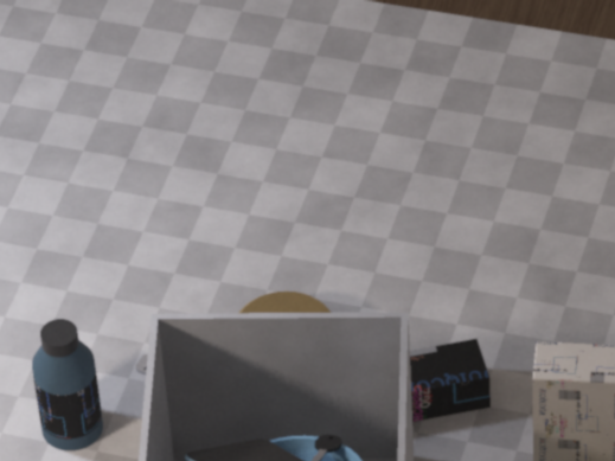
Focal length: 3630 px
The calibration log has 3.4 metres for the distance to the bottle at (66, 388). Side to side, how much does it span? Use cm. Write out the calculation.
Depth = 340.0 cm (from the question)
Opposite edges: (36, 389), (96, 380)
Apparent size = √((96 − 36)² + (389 − 380)²) = 61 px
Actual size = depth × apparent size ÷ focal length = 340.0 × 61 ÷ 3630 = 5.7 cm
